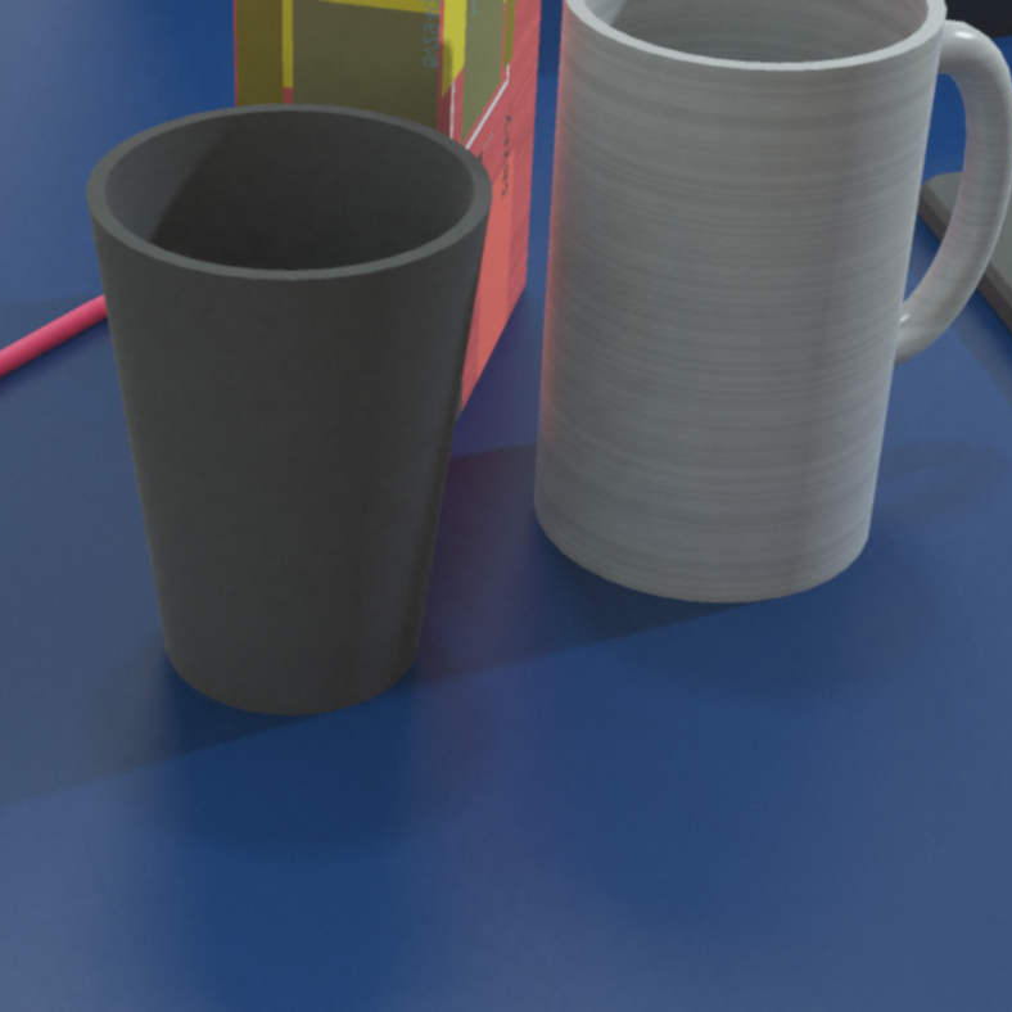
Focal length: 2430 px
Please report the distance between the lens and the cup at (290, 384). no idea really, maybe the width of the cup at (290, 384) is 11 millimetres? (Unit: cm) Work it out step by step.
Physical span ≈ 5.7 cm
Opposite edges: (128, 436), (461, 377)
Span in the image = √((461 − 128)² + (436 − 377)²) = 338 px
Distance = focal length × physical span / span in the image = 2430 × 5.7 / 338 = 41.0 cm
